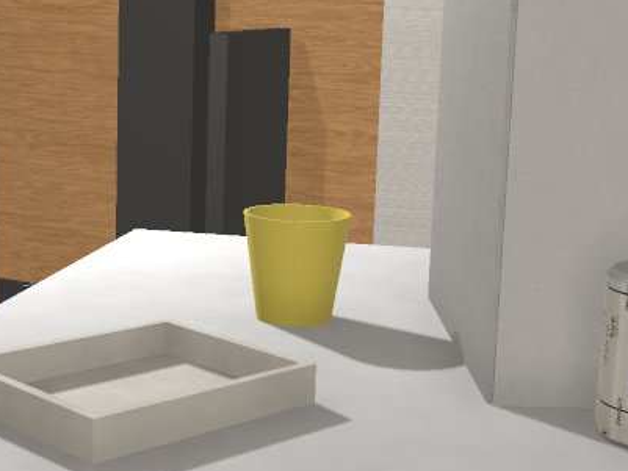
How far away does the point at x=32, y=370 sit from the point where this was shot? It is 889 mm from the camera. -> No need to estimate: it's 889 mm.
